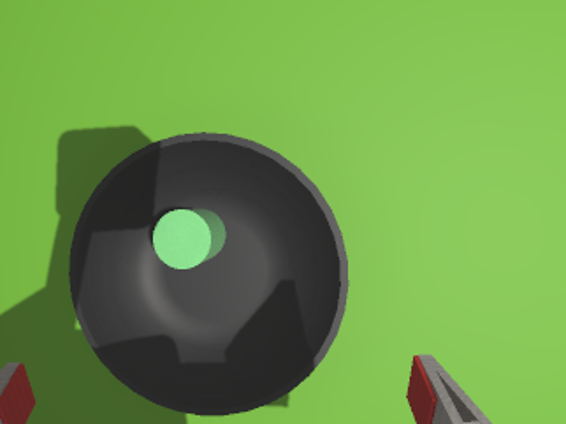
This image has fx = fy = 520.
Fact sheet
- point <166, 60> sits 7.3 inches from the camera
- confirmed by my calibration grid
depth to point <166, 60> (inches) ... 7.3
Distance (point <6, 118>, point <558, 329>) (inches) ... 9.1
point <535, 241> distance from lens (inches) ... 7
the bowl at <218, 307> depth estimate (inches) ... 7.2
